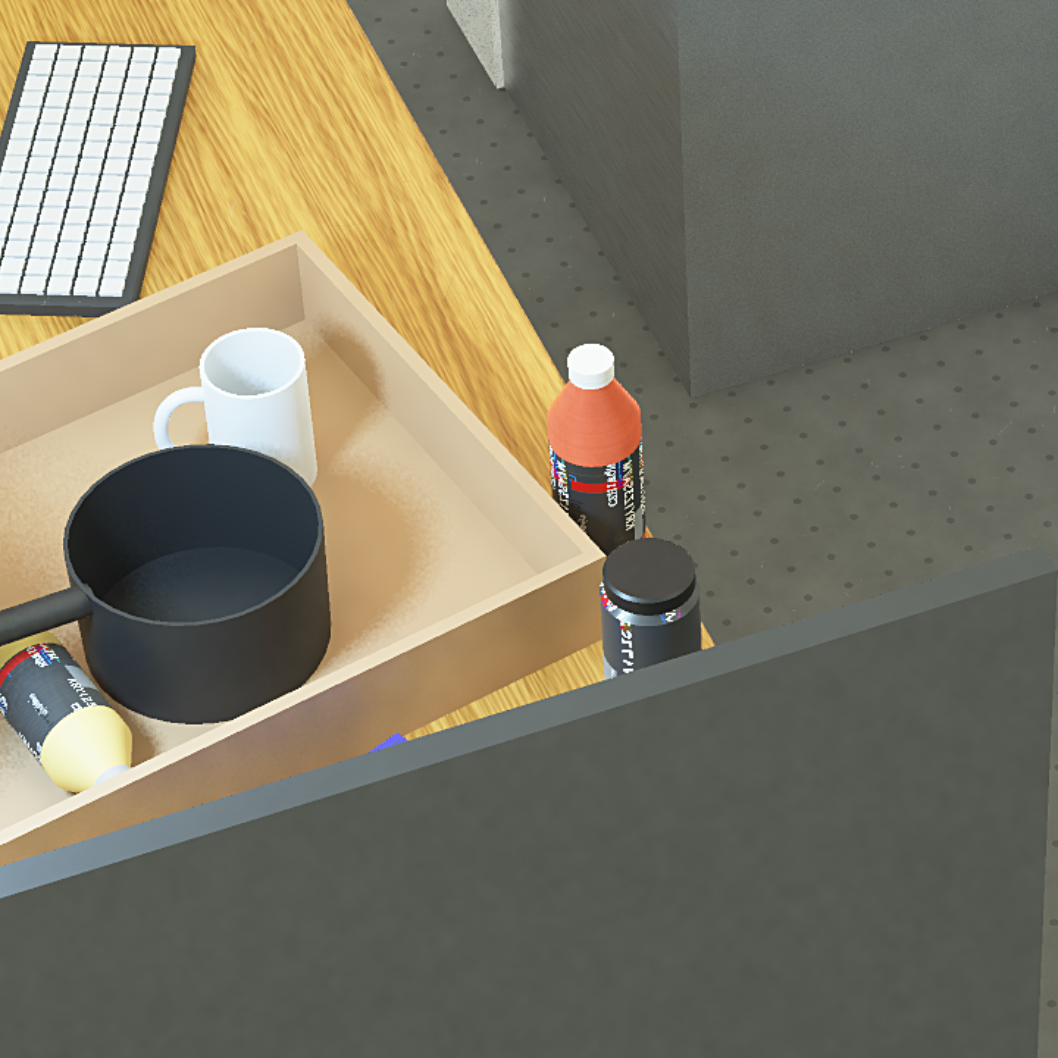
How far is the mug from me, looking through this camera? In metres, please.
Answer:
3.08 m.
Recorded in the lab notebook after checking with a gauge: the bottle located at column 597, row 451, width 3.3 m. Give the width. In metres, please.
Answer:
About 0.06 m, going by the photo. Is 3.3 m a typo?
